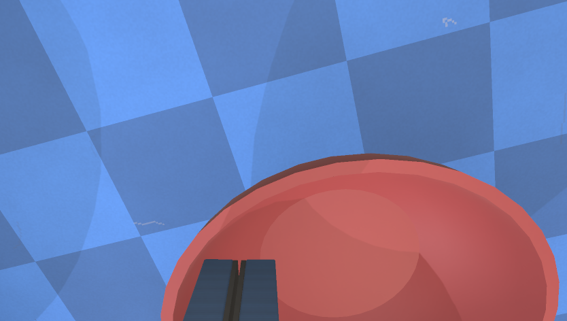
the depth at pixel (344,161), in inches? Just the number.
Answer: 3.1
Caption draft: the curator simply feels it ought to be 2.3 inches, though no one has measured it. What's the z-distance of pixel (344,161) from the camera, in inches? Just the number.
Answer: 3.1
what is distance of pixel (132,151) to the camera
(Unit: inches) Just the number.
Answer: 4.5
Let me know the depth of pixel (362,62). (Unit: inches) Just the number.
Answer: 4.2
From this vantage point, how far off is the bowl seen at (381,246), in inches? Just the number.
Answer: 5
